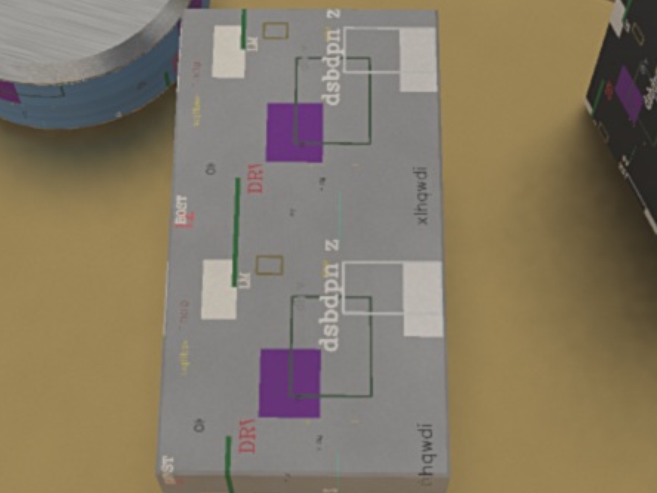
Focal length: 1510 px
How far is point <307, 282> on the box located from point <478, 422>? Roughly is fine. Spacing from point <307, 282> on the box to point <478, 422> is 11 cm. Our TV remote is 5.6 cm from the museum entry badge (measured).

11 cm.

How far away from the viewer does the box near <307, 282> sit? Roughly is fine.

About 45 cm.

